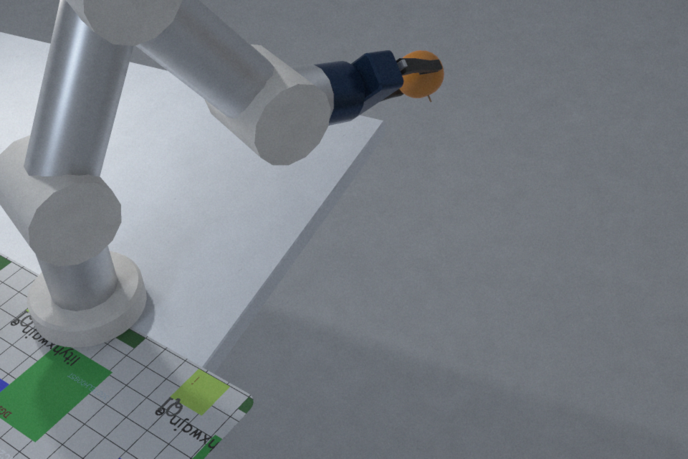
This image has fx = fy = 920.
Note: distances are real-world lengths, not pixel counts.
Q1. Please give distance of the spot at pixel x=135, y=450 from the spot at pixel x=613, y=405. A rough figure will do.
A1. Around 51 in

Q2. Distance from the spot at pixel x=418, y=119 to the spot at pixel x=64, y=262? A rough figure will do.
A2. Around 75 in

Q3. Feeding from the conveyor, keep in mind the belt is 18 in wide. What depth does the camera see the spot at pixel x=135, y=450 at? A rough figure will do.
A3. Around 37 in

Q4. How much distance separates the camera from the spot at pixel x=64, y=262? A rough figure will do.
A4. Around 39 in

